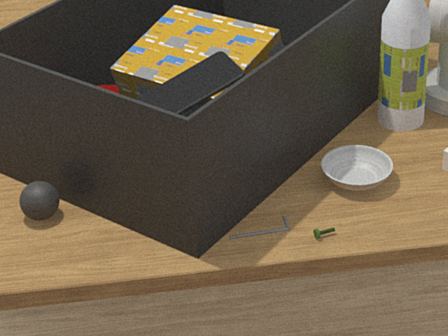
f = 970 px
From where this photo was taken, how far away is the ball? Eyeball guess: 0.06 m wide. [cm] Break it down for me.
Physical size ≈ 5.5 cm
Edge pixels: (25, 187), (53, 214)
Size in pixels = sqrt((53 - 25)^2 + (214 - 187)^2) = 39 px
Depth = focal length * physical size / size in pixels = 970 * 5.5 / 39 = 136.8 cm
